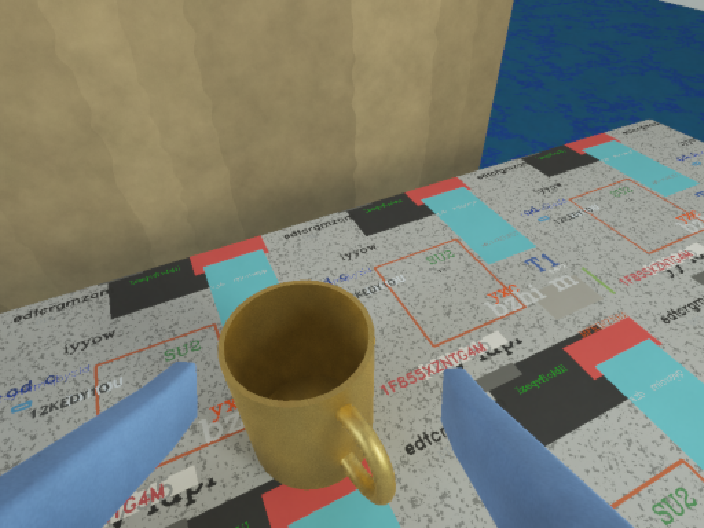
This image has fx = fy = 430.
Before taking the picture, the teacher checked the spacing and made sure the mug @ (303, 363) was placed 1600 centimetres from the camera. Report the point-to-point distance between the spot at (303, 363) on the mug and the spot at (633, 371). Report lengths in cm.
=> about 23.3 centimetres
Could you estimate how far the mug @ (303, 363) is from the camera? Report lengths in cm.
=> Roughly 29.4 centimetres. The 1600 centimetres figure must have the wrong number or unit.
